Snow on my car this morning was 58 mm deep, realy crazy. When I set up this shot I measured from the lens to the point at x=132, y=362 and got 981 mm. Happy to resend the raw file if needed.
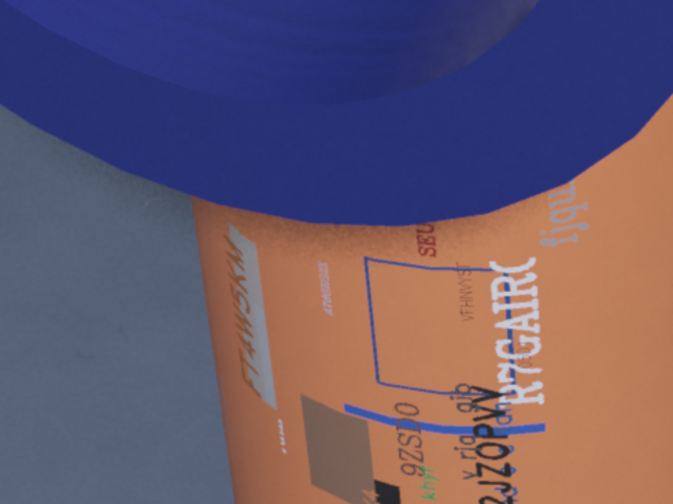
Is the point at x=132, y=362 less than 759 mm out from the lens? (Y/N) N
